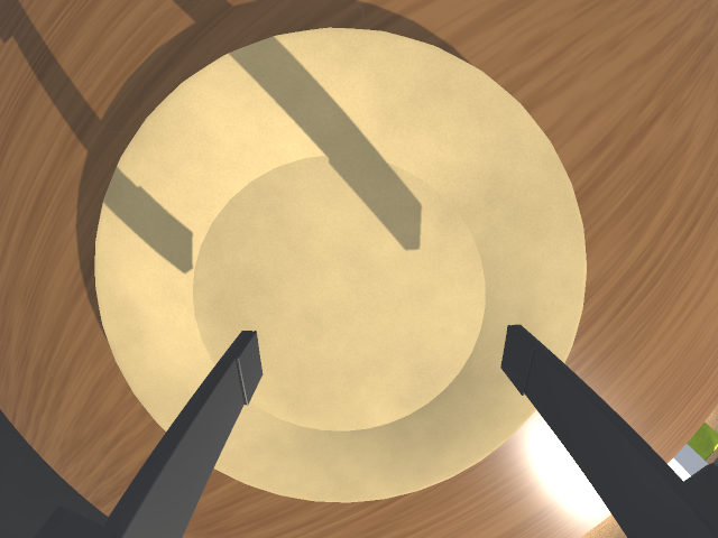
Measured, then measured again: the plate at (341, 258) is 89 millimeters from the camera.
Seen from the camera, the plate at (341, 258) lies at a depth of 89 millimeters.
